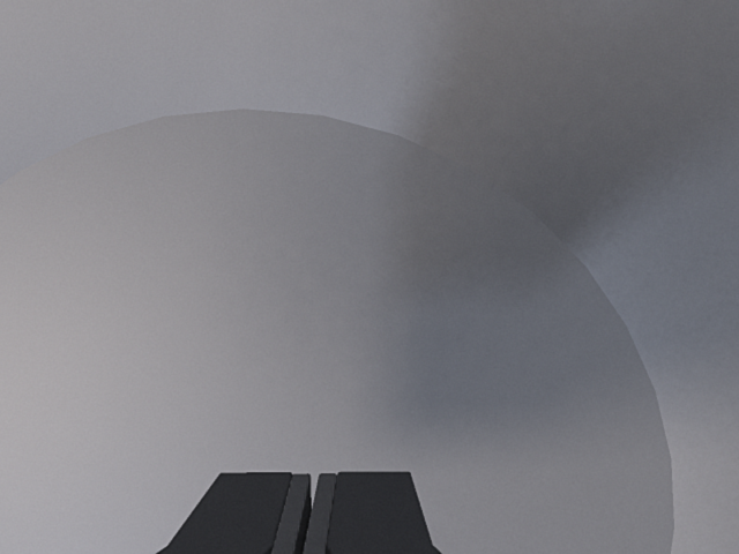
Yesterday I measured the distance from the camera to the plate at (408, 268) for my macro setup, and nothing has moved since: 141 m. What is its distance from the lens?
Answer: That 141 m doesn't fit this picture. I'd estimate 141 millimeters.
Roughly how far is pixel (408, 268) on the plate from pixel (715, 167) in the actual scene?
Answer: Around 49 millimeters, point to point.
